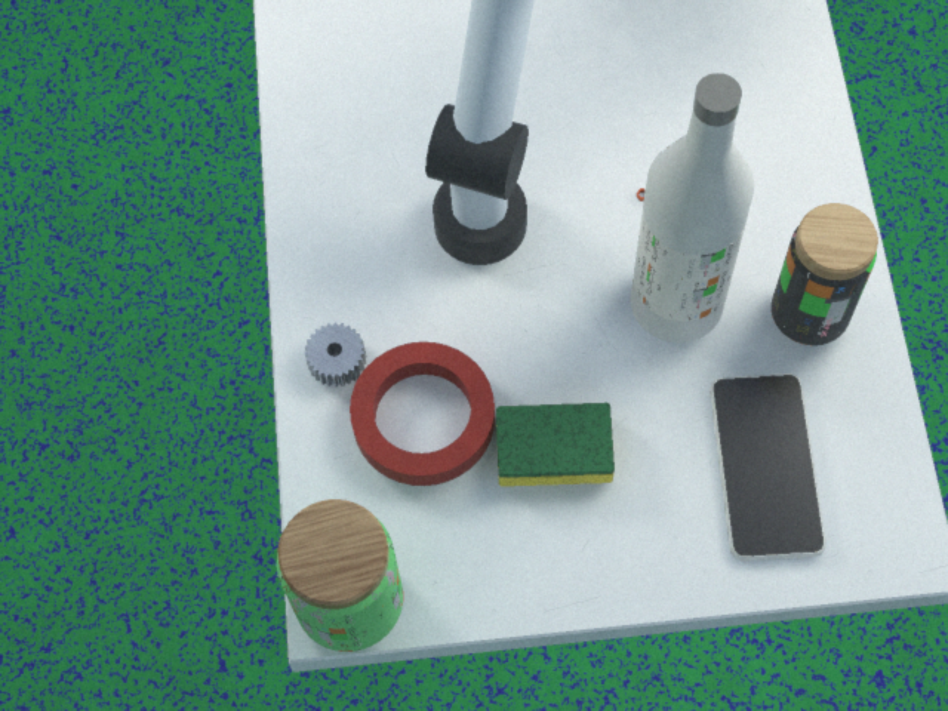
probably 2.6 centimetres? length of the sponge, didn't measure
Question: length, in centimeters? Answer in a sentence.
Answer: The longest visible dimension of the sponge is 8.7 centimetres.

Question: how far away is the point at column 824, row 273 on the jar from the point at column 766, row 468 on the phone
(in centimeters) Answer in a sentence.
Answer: A straight line from the point at column 766, row 468 on the phone to the point at column 824, row 273 on the jar would be 16.2 centimetres long.

